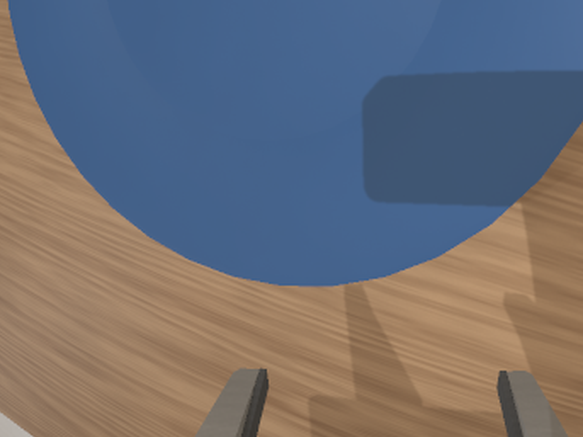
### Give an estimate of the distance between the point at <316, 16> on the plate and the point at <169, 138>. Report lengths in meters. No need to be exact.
0.08 m

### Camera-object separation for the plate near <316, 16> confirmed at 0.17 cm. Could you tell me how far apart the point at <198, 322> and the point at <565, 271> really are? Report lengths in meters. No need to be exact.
0.17 m

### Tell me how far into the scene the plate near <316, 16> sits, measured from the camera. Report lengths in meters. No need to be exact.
That 0.17 cm doesn't fit this picture. I'd estimate 0.17 m.

